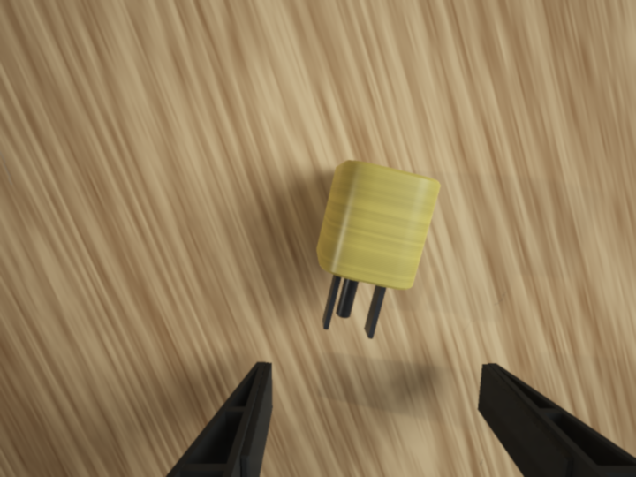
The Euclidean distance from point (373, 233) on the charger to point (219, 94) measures 6.9 cm.
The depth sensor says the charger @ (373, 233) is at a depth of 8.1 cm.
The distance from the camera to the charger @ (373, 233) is 8.1 cm.
